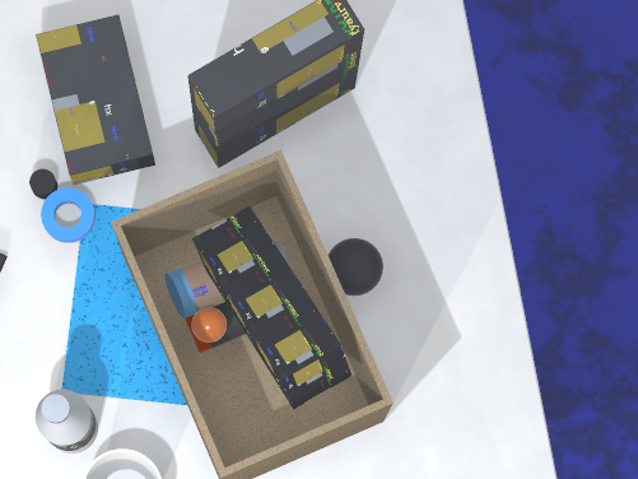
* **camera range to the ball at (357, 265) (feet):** 9
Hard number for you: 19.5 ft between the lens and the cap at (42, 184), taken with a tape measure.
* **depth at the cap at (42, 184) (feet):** 19.5
